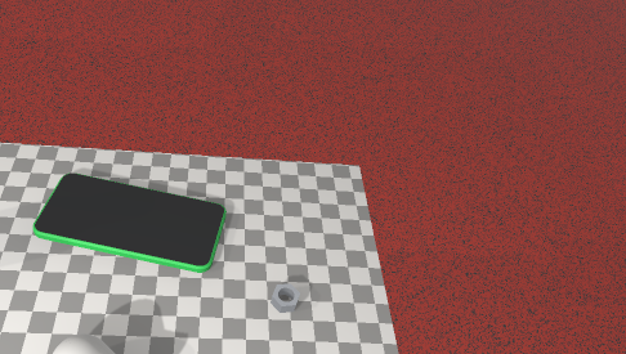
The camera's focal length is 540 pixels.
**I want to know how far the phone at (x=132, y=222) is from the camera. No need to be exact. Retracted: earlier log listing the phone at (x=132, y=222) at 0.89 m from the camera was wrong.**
About 0.43 m.

